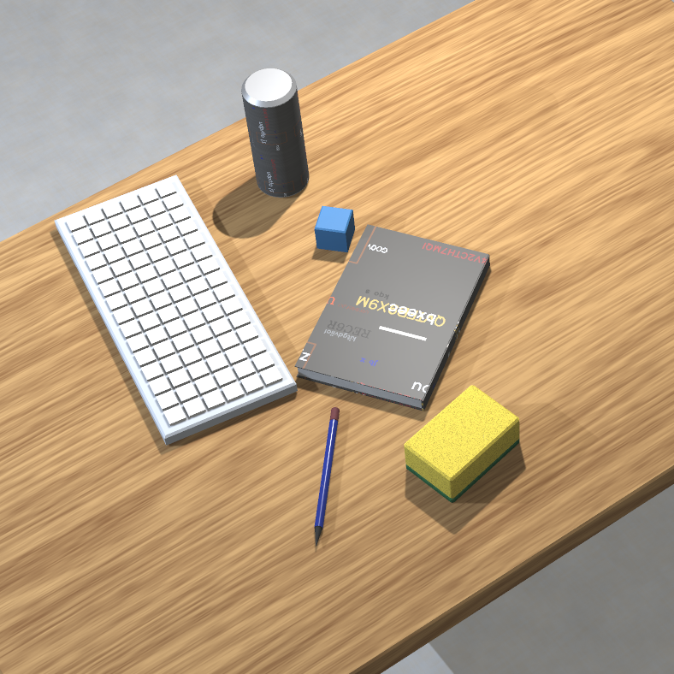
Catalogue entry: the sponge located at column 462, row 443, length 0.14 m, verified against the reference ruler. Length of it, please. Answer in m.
0.14

